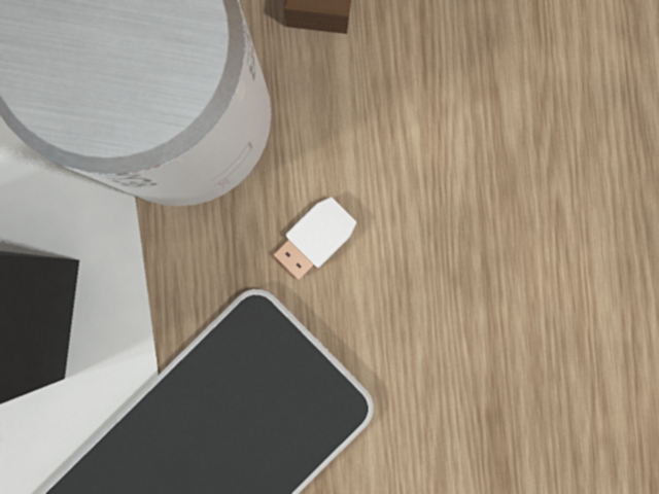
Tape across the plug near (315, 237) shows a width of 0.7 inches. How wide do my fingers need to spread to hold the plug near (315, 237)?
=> 0.7 inches
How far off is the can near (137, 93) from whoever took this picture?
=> 8.3 inches
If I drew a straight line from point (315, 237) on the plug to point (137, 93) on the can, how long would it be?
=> 4.5 inches
